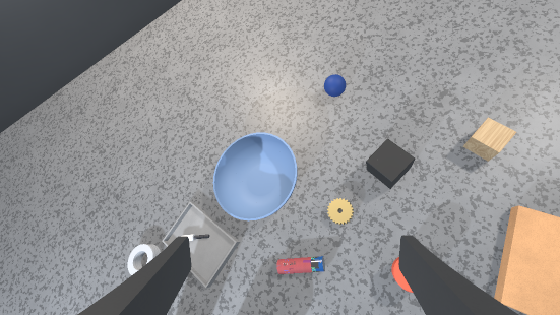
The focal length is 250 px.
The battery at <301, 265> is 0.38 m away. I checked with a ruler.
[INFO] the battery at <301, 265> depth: 0.38 m
